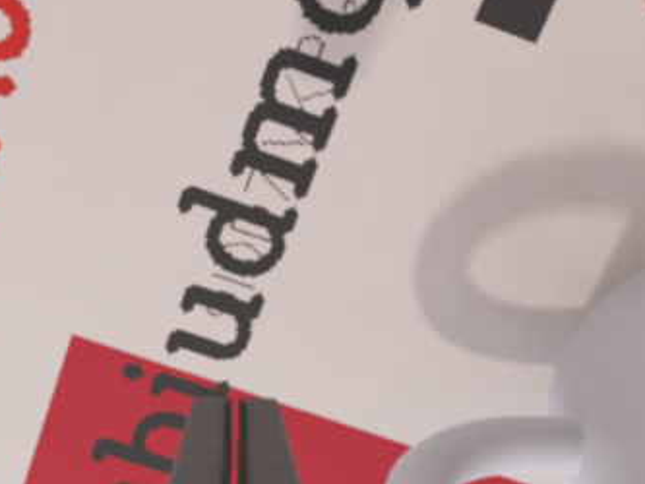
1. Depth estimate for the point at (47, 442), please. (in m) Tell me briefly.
Roughly 0.195 m.
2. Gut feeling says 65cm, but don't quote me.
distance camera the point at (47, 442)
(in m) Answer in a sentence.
The depth is 0.195 m.
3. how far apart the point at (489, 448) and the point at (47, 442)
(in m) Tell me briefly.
About 0.089 m, straight-line.
